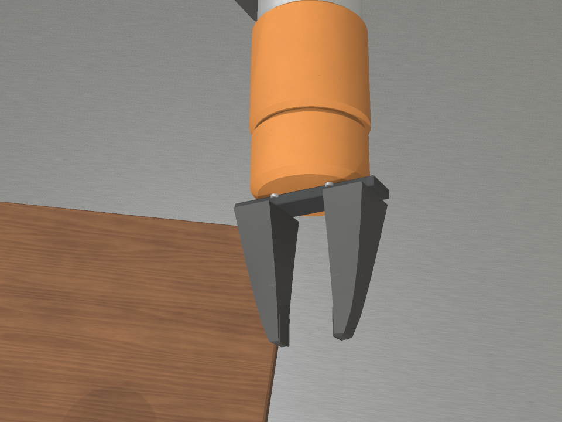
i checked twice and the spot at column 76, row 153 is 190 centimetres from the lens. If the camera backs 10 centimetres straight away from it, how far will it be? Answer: That comes to 200 centimetres.
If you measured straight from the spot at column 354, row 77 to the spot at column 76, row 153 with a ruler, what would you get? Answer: Straight line: 145.8 centimetres.
